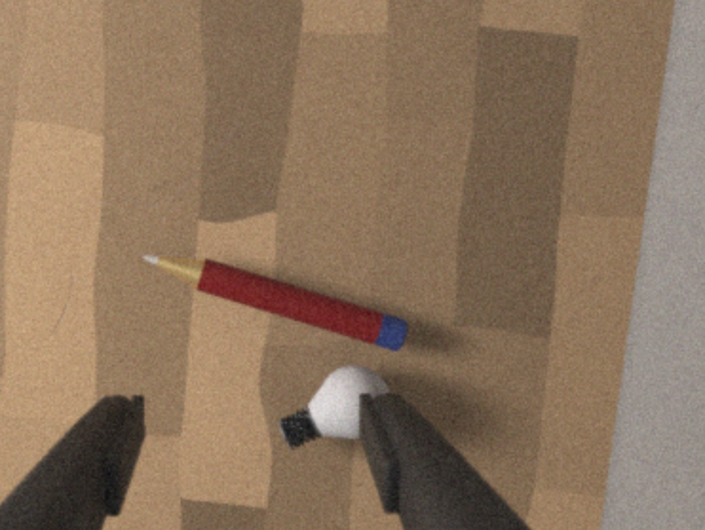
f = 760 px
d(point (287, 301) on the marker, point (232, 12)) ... 0.099 m
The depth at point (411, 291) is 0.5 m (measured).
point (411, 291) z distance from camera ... 0.5 m
